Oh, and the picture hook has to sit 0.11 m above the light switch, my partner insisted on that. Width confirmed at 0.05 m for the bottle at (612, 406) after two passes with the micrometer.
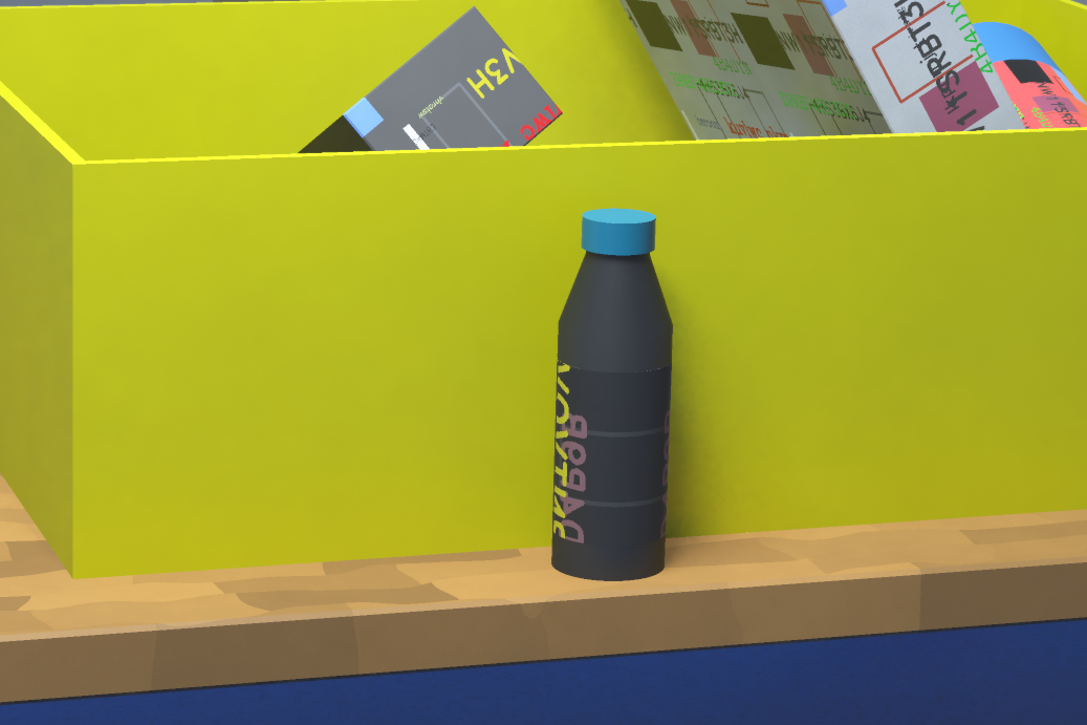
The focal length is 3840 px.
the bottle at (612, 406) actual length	0.16 m
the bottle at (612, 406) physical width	0.05 m
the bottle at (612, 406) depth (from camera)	1.67 m
